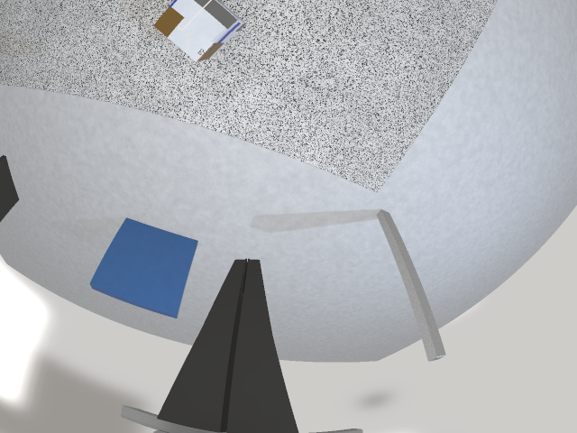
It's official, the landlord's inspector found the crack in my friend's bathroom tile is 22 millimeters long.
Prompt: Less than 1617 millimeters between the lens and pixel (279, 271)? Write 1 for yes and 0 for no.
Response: 0

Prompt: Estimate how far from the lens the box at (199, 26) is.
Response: 181 millimeters

